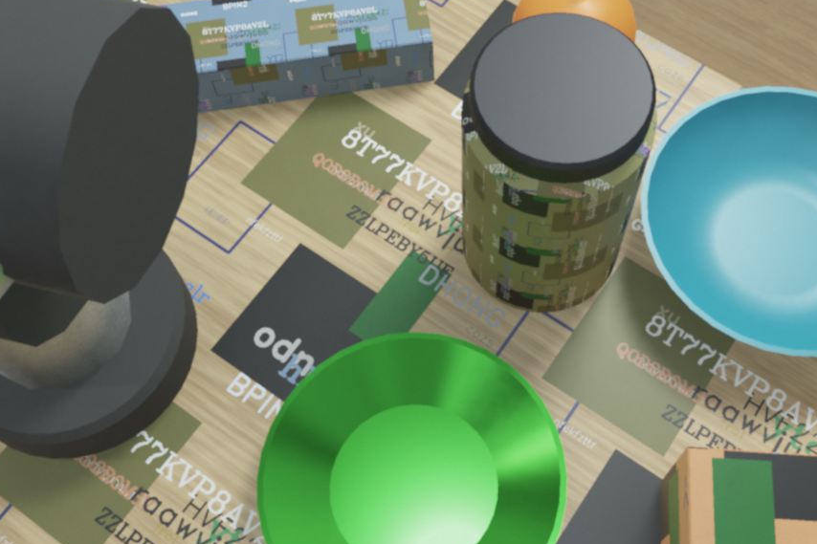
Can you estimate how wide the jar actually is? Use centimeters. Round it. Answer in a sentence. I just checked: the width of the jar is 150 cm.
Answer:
I think there's been a mix-up: it looks like 8 cm, not 150 cm.
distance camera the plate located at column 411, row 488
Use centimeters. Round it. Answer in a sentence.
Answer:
That's 51 cm.
